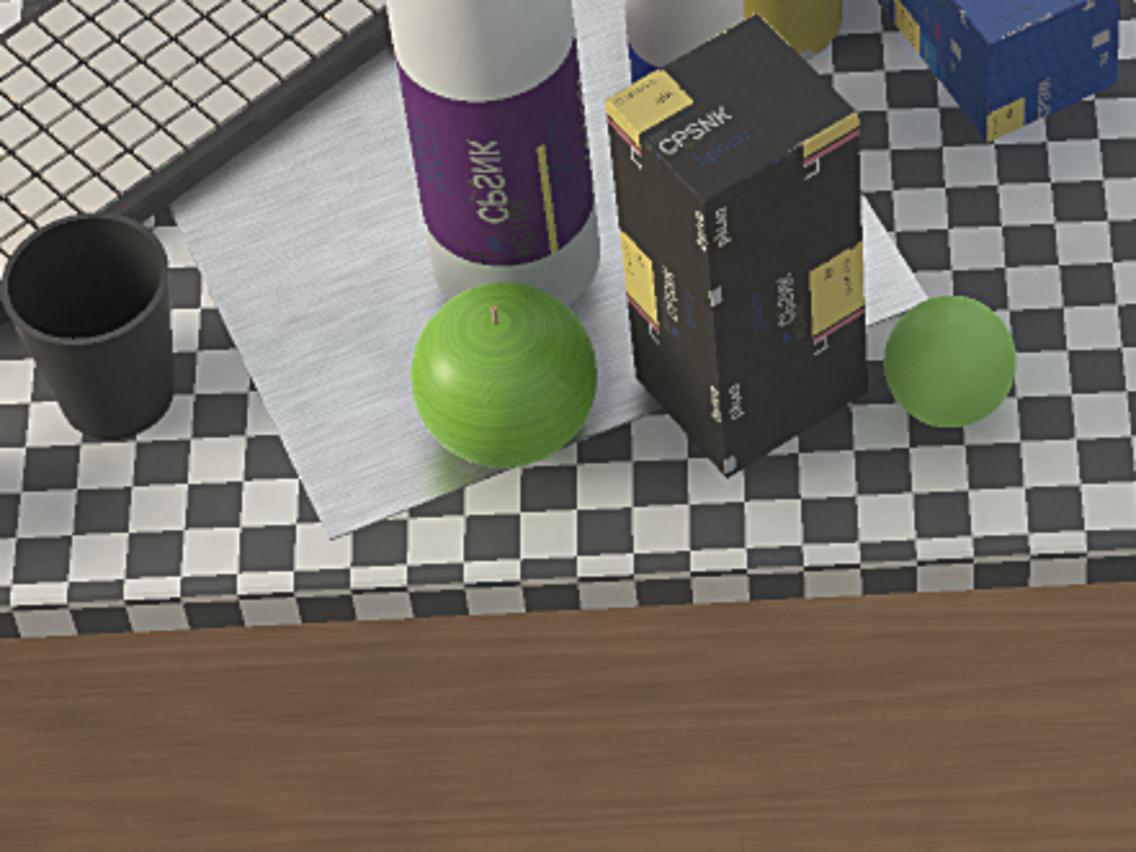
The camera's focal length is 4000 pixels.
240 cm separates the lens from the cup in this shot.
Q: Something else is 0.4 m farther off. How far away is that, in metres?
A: 2.8 m
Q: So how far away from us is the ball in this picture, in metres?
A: 2.32 m
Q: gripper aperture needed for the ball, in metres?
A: 0.08 m
